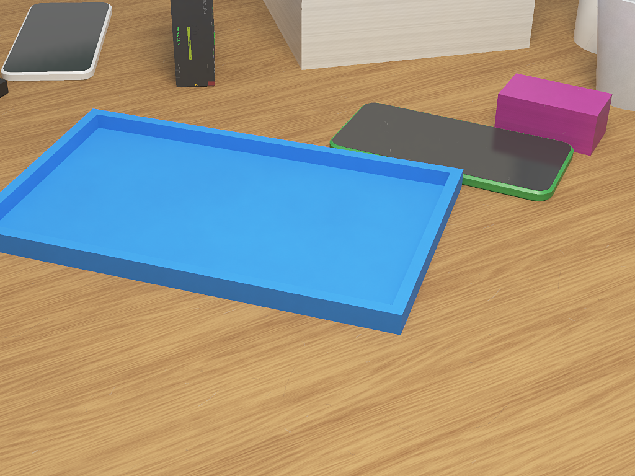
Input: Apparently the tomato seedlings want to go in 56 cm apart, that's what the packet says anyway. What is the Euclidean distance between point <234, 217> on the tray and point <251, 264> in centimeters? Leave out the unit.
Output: 5.4
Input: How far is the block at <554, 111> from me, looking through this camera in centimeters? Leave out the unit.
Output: 75.2
